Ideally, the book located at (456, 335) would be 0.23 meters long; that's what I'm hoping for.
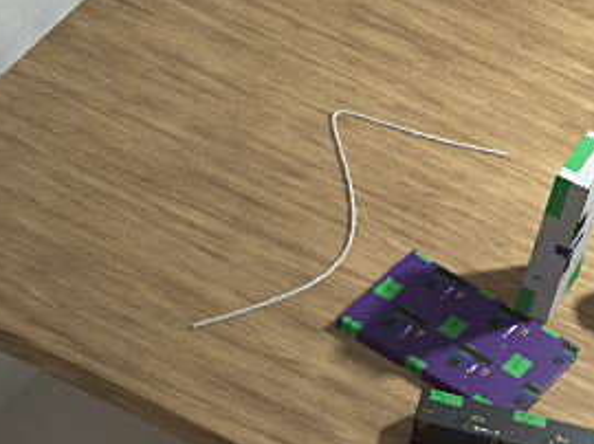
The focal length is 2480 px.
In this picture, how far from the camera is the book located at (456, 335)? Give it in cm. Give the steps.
Actual span ≈ 21.3 cm
Edges: (372, 287), (546, 390)
Span in pixels = √((546 − 372)² + (390 − 287)²) = 202 px
Depth = focal length × actual span / span in pixels = 2480 × 21.3 / 202 = 261.5 cm
